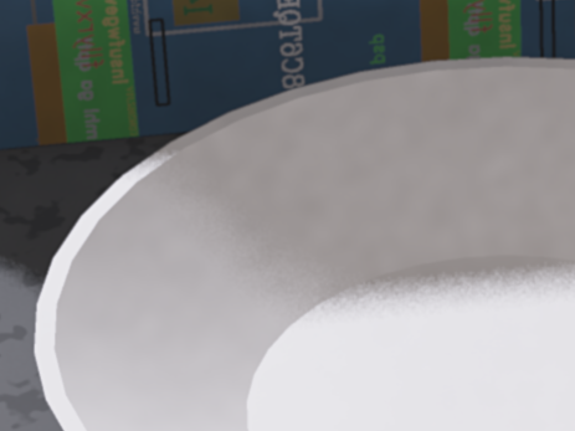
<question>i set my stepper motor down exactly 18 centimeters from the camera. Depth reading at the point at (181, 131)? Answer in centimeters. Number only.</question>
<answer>66</answer>
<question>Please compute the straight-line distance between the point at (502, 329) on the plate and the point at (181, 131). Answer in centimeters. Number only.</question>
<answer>9</answer>
